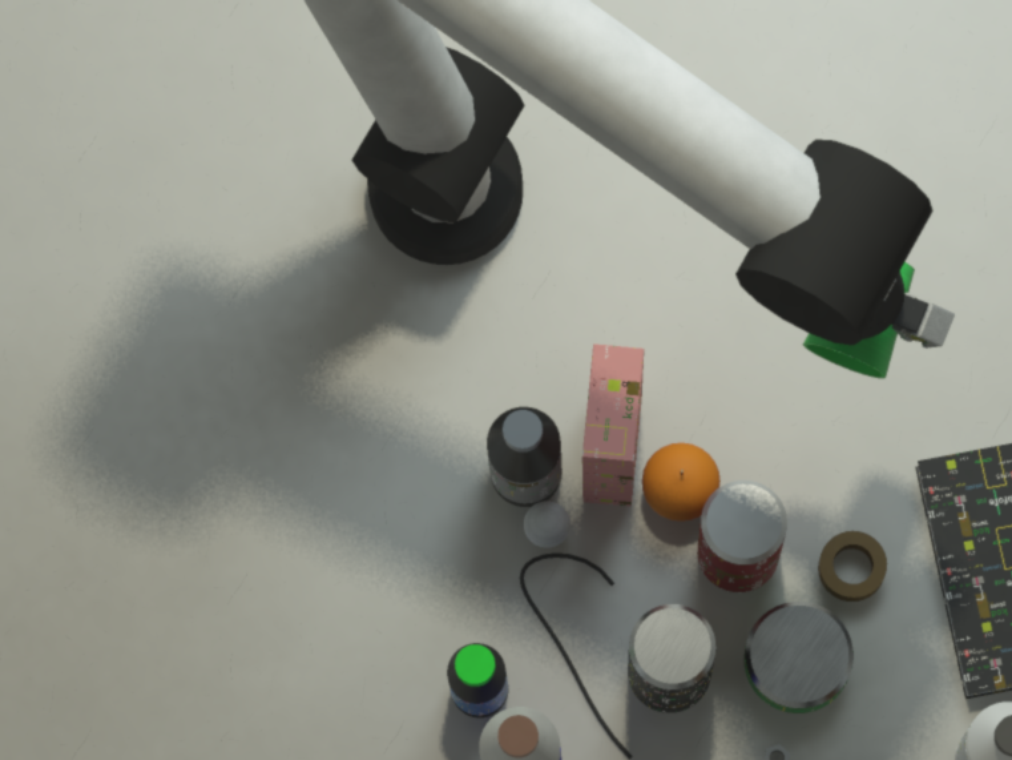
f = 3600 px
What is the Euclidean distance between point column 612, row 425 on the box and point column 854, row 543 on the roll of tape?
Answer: 0.25 metres
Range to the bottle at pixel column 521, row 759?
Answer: 2.65 metres
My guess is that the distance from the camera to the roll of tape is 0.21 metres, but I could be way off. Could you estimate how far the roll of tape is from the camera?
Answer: 2.85 metres
